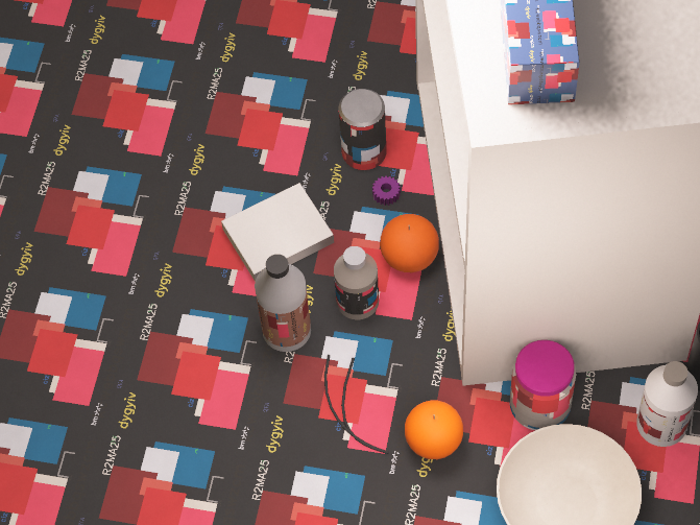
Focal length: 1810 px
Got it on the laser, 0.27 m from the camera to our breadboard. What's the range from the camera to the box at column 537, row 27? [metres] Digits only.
1.96
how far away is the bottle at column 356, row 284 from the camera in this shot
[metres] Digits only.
2.46
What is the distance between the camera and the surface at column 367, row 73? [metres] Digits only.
2.75
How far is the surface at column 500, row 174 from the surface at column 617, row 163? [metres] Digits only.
0.13
